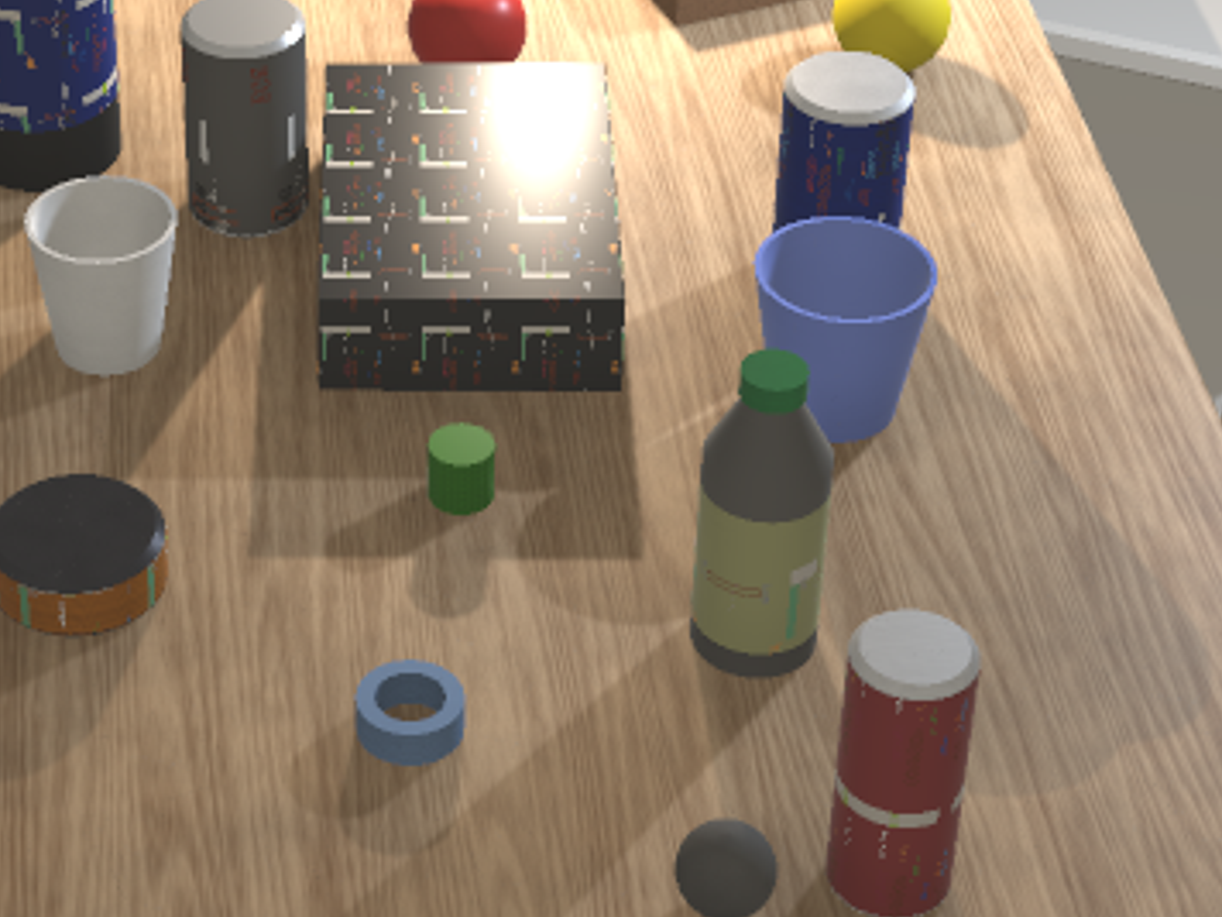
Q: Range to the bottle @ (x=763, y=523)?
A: 152 cm
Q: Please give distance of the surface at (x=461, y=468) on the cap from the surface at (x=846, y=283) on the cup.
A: 23 cm
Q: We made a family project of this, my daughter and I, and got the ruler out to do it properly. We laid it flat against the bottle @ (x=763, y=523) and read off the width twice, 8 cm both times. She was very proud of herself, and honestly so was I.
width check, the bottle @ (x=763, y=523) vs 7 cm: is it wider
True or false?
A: True
